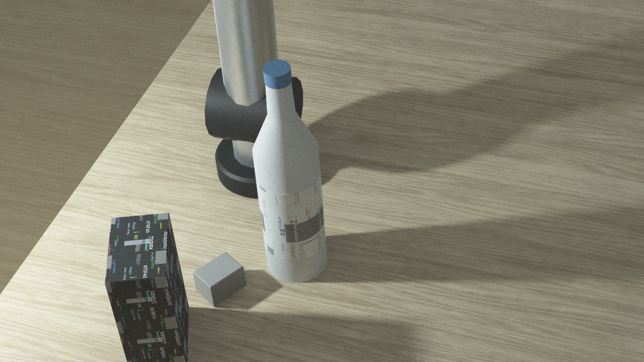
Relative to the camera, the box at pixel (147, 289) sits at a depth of 1.16 m.
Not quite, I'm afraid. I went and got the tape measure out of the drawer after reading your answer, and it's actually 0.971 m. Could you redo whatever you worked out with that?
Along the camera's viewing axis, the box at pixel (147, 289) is 0.971 m out.
